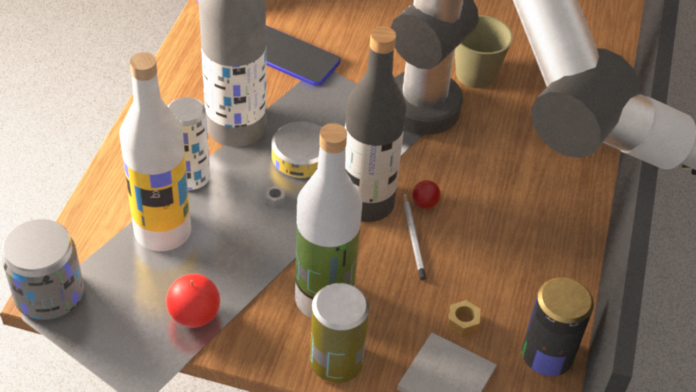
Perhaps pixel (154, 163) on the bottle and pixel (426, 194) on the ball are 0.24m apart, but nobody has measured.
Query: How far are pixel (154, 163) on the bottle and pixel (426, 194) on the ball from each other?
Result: 0.38m.
